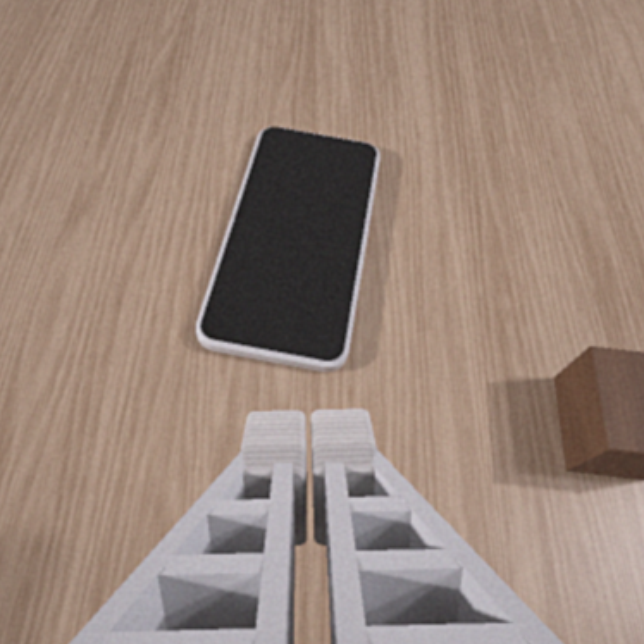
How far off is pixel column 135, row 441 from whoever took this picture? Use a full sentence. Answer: The camera is separated from pixel column 135, row 441 by 21.6 cm.
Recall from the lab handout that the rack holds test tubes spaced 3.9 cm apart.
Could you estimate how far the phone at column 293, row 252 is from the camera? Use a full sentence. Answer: Relative to the camera, the phone at column 293, row 252 sits at a depth of 26.2 cm.
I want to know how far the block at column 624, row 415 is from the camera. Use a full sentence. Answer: The block at column 624, row 415 sits 20.5 cm from the camera.
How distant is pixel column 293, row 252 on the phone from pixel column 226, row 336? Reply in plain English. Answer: Straight-line distance, pixel column 293, row 252 on the phone to pixel column 226, row 336: 5.7 cm.
